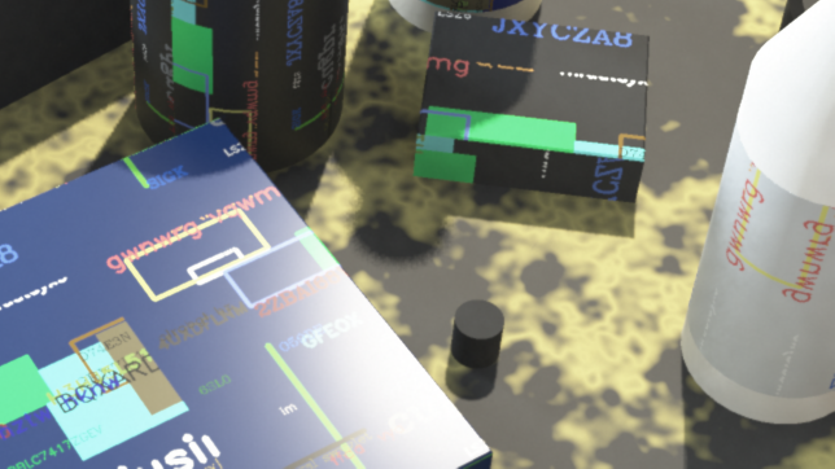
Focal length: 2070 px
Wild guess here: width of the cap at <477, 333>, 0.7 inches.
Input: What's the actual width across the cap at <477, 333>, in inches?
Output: The width across the cap at <477, 333> works out to 0.6 inches.
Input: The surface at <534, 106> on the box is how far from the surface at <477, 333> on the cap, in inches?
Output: Measured in 3D, the distance from the surface at <477, 333> on the cap to the surface at <534, 106> on the box is 4.2 inches.
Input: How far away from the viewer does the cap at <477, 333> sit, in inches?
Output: In camera coordinates, the cap at <477, 333> has a depth of 28 inches.
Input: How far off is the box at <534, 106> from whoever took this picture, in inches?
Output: The box at <534, 106> is at a depth of 30.5 inches.
